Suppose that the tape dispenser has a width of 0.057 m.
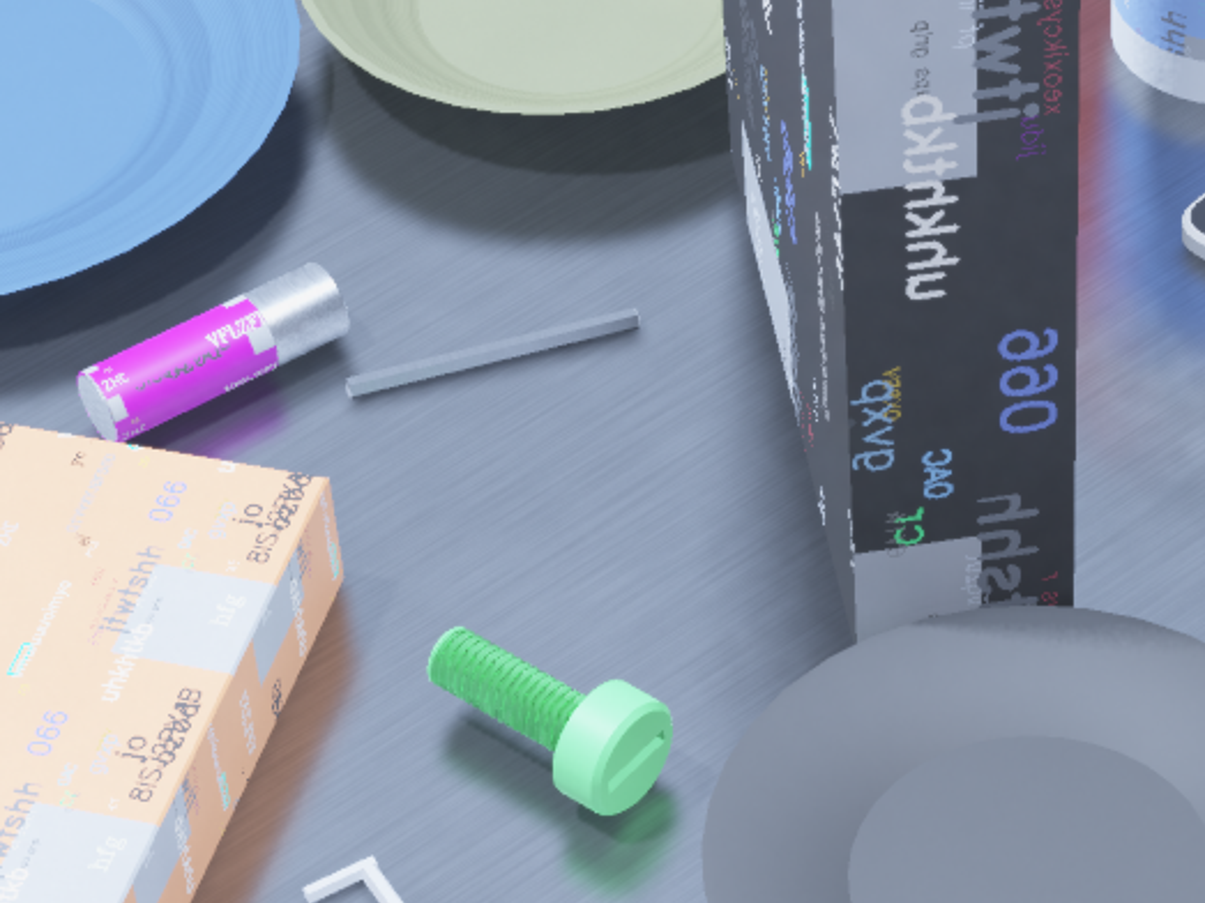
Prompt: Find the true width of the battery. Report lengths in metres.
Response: 0.02 m wide.

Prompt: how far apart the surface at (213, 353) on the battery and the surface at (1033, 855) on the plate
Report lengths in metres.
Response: That's roughly 0.266 m.

